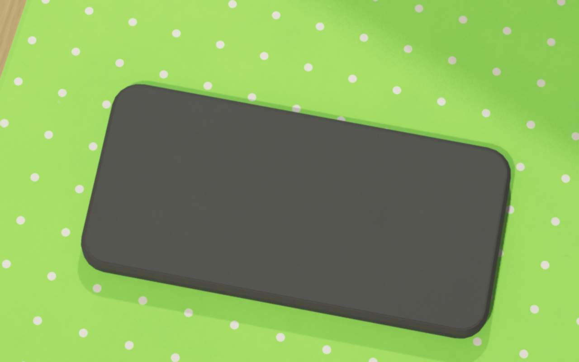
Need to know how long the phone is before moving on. ~14.3 centimetres
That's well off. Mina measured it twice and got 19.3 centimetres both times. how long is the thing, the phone 19.3 centimetres
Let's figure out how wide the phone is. ~9.4 centimetres
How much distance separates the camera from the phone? ~93.4 centimetres
